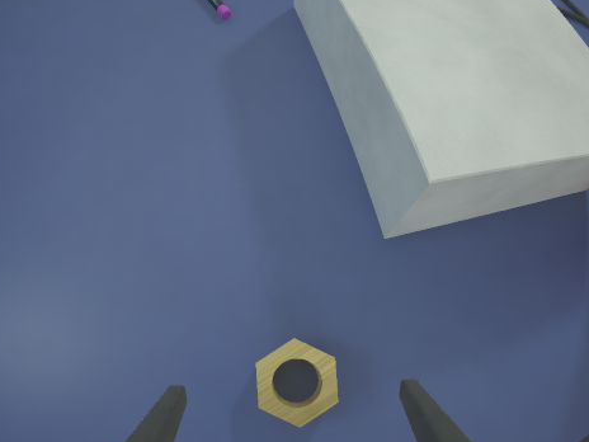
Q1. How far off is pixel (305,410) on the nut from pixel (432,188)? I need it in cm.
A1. approx. 9.8cm

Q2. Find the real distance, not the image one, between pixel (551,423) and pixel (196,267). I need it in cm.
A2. approx. 20.7cm

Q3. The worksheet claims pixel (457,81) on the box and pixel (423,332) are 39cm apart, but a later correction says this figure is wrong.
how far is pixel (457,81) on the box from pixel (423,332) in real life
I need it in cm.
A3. approx. 11.3cm

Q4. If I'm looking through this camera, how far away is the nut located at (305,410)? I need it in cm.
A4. approx. 13.2cm

